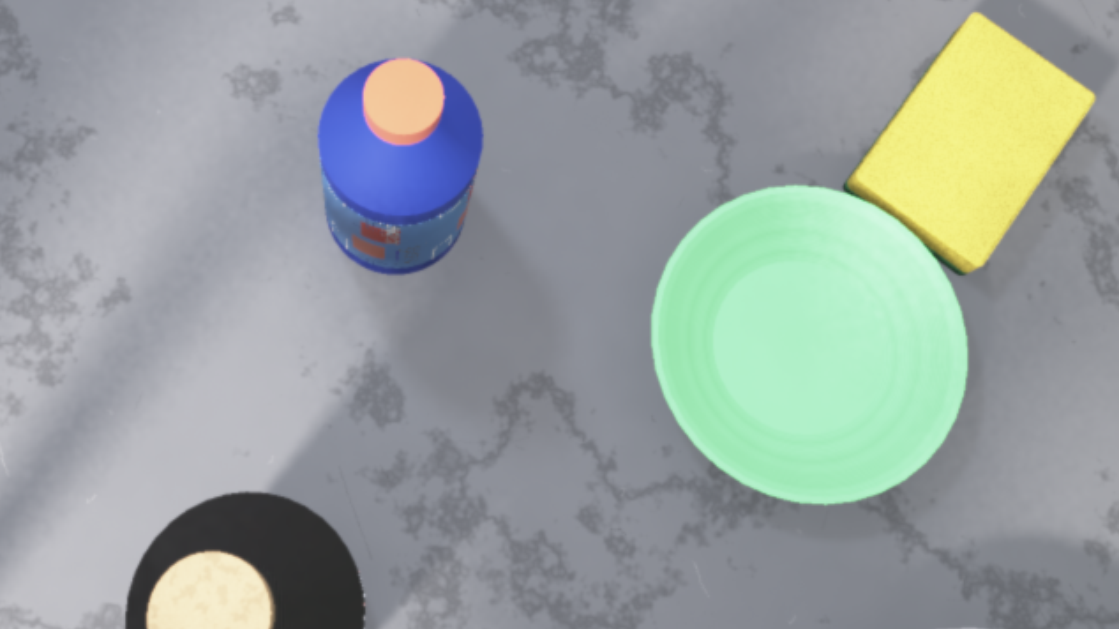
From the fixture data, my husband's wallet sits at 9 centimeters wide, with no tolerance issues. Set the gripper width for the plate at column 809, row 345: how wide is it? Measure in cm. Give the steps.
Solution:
Distance from the camera ~ 67.8 cm
Edge pixels: (694, 228), (925, 459)
Size in pixels = sqrt((925 - 694)**2 + (459 - 228)**2) = 327 px
Focal length ~ 1490 px
Physical size = distance from the camera * size in pixels / focal length = 67.8 * 327 / 1490 = 14.9 cm
